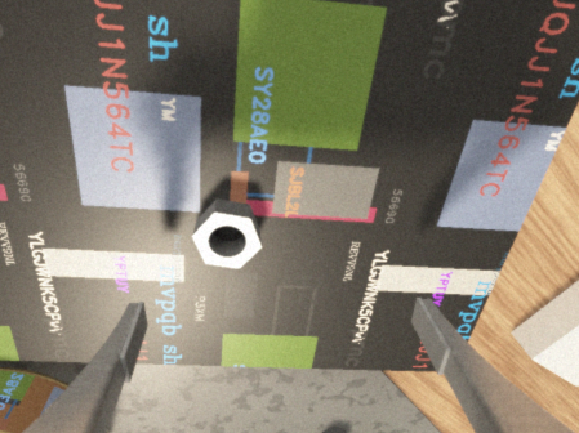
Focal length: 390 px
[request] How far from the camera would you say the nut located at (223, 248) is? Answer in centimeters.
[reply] 13.2 cm
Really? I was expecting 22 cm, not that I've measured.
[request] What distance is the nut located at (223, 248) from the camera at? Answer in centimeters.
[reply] 13.2 cm
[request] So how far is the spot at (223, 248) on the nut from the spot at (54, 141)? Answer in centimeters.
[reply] 6.1 cm
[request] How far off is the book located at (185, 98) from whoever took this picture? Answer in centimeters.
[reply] 11.1 cm
